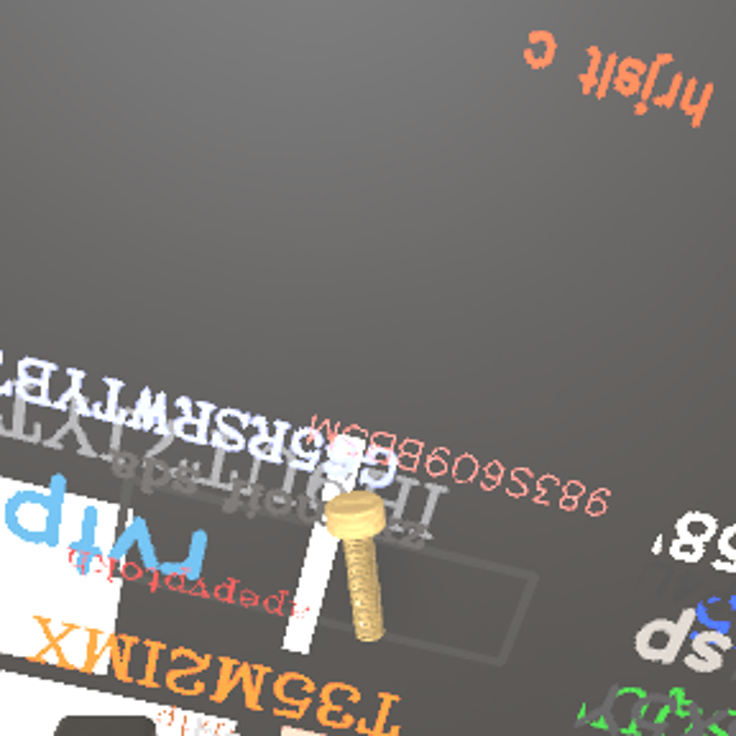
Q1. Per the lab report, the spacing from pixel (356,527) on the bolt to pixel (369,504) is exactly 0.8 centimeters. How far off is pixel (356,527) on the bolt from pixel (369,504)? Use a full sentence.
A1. The straight-line distance between pixel (356,527) on the bolt and pixel (369,504) is 0.8 centimeters.

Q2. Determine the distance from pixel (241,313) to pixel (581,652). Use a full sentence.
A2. The vector from pixel (241,313) to pixel (581,652) has a length of 14.7 centimeters.

